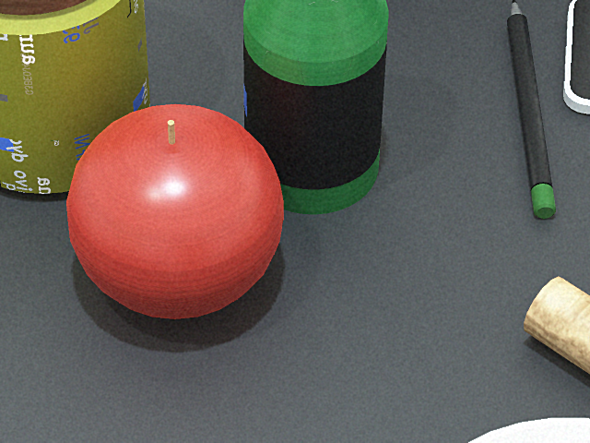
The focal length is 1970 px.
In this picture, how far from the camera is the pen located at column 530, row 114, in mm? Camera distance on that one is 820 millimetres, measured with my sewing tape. The depth is 820 millimetres.
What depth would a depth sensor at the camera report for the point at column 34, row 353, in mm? Depth: 746 millimetres.
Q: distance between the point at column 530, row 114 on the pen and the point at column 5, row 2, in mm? Straight line: 230 millimetres.
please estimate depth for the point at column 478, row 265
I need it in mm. The depth is 777 millimetres.
